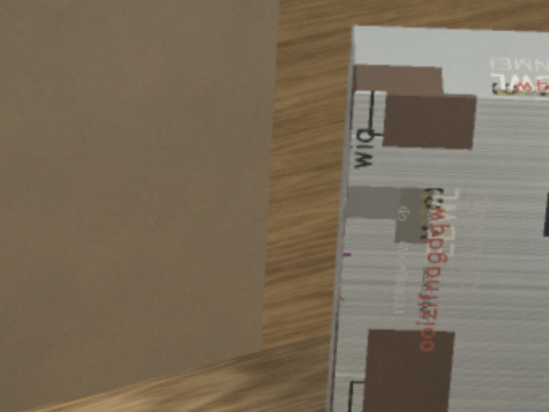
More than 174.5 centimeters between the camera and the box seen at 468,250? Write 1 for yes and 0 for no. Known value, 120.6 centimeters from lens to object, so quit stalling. 0
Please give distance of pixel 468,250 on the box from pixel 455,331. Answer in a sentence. It comes to 3.5 centimeters.
